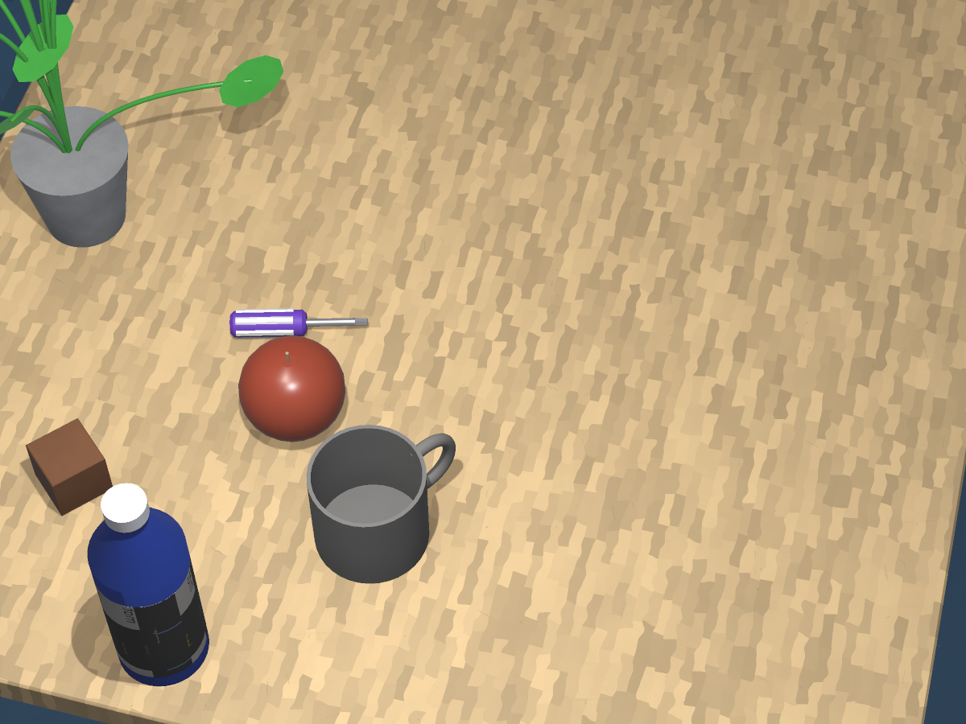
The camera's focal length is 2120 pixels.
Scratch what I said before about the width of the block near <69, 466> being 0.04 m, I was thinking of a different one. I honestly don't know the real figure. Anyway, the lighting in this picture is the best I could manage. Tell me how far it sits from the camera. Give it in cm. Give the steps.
Actual size ≈ 4.9 cm
Endpoints: (40, 482), (99, 450)
Apparent size = sqrt((99 - 40)^2 + (482 - 450)^2) = 67 px
Depth = focal length * actual size / apparent size = 2120 * 4.9 / 67 = 155.0 cm
